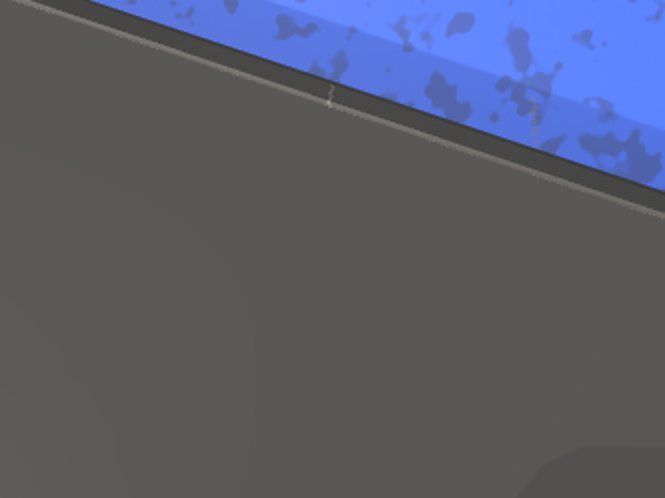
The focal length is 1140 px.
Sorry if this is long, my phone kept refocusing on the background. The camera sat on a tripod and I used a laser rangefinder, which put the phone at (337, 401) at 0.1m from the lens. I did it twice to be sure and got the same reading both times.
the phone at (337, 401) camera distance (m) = 0.1
